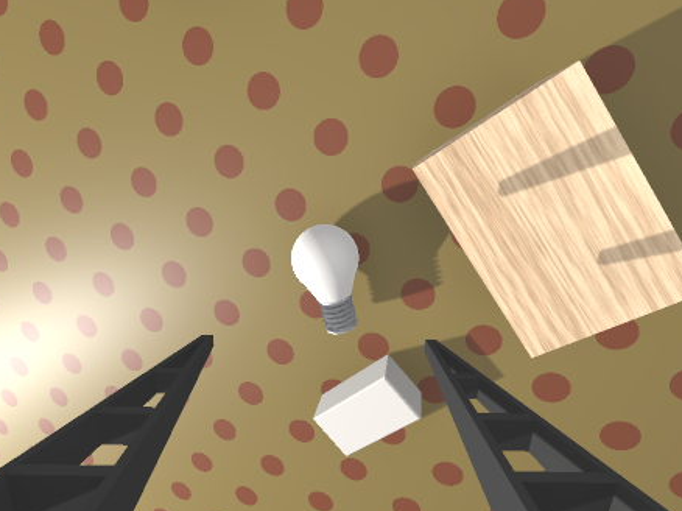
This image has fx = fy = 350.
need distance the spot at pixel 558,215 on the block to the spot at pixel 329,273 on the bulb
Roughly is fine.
about 9 centimeters
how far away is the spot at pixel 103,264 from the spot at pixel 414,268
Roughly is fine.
about 20 centimeters
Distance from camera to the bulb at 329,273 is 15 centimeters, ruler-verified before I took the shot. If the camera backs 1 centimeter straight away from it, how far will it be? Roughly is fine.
16 centimeters
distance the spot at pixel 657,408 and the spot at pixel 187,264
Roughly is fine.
about 25 centimeters
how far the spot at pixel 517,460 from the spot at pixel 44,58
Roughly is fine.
about 33 centimeters
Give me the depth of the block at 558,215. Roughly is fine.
about 12 centimeters
